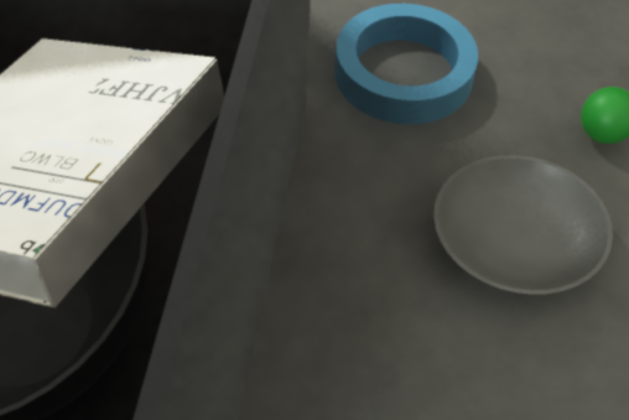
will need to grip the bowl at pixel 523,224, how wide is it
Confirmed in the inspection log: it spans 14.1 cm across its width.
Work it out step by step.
Real size ≈ 14.1 cm (from the question)
So the width is 14.1 cm.
